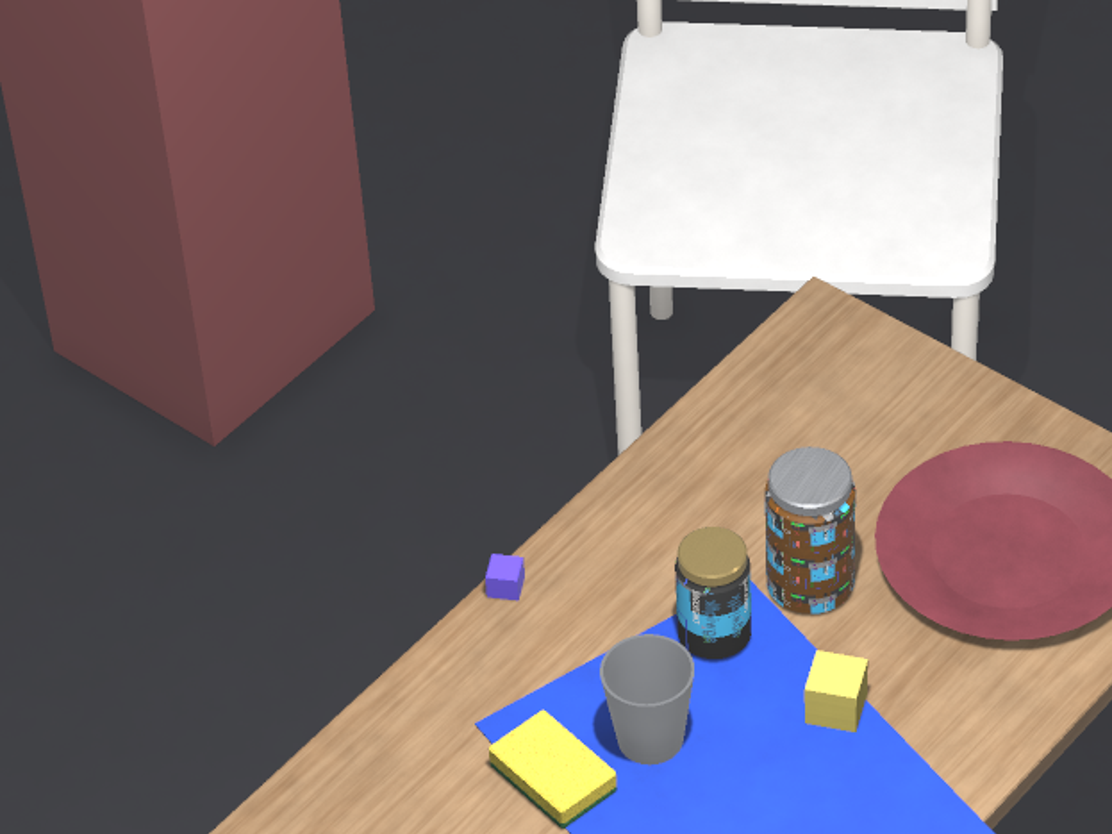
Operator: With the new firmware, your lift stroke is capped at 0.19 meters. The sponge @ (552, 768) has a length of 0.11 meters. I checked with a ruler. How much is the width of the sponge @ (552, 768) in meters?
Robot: 0.08
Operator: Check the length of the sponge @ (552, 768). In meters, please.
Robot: 0.11
